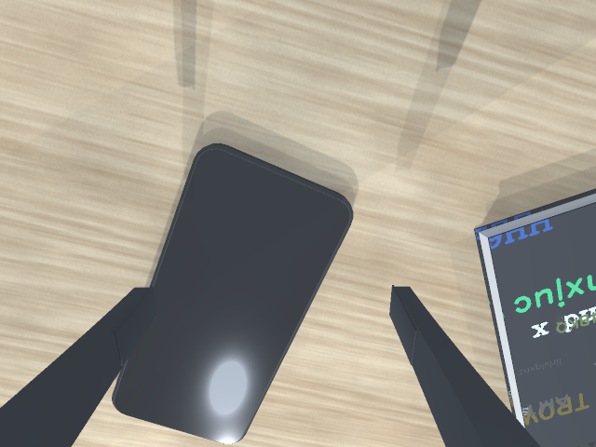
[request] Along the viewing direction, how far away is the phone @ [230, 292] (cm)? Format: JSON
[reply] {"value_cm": 16.9}
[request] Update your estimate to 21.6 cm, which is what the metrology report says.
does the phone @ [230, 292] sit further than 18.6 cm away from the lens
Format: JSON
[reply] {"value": true}
